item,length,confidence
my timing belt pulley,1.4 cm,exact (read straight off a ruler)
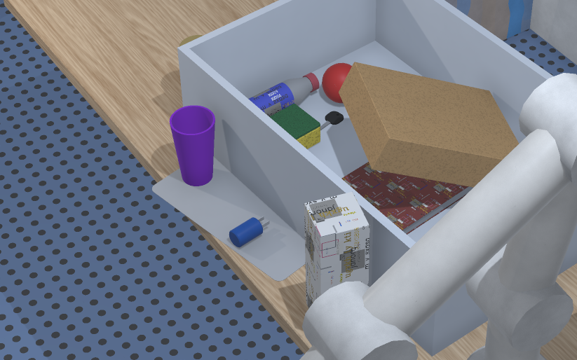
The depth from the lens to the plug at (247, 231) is 213 cm.
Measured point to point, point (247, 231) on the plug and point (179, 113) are 22 cm apart.
